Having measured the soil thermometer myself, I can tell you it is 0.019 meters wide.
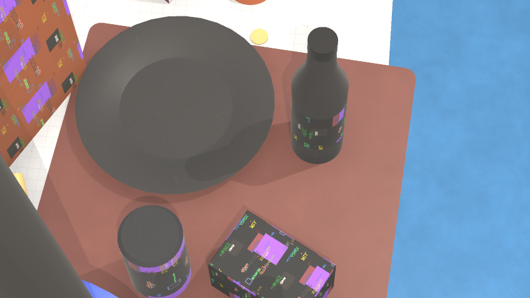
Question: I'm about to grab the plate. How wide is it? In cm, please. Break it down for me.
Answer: Depth ≈ 134.4 cm
Opposite edges: (75, 109), (274, 101)
Size in the image = √((274 - 75)² + (109 - 101)²) = 199 px
Focal length ≈ 1160 px
Real size = depth · size in the image / focal length = 134.4 · 199 / 1160 = 23.1 cm
